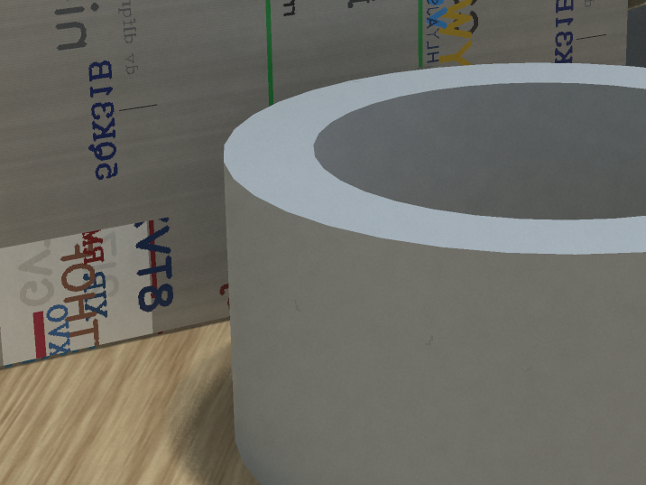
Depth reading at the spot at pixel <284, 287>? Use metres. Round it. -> 0.28 metres
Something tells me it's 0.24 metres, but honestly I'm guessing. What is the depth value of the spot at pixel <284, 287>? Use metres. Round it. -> 0.28 metres
